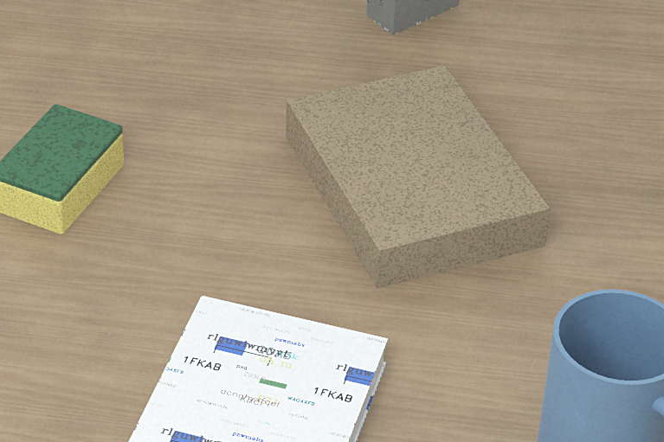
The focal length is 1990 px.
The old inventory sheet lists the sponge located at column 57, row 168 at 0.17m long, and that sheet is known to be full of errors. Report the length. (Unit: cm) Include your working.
Depth: about 136.4 cm
Endpoints: (14, 216), (100, 118)
Span in the image = sqrt((100 - 14)^2 + (216 - 118)^2) = 130 px
True span = depth * span in the image / focal length = 136.4 * 130 / 1990 = 8.9 cm
